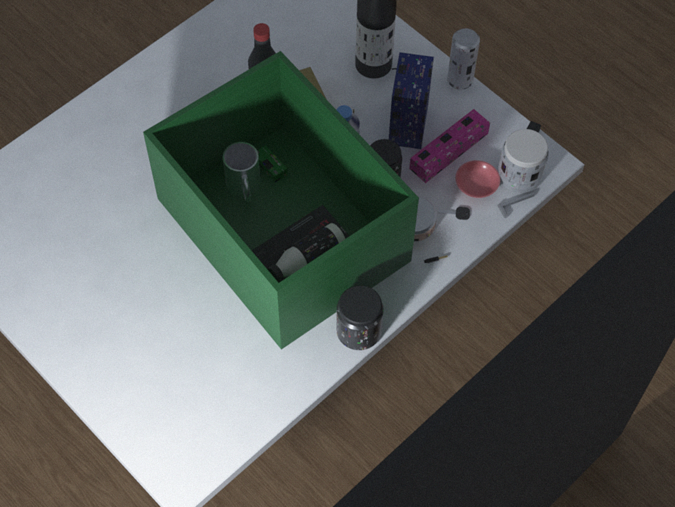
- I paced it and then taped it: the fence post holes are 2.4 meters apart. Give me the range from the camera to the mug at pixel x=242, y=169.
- 2.4 meters
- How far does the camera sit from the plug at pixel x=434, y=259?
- 2.3 meters
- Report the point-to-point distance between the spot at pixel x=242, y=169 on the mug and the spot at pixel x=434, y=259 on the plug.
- 0.4 meters
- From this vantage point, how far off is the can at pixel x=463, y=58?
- 2.4 meters
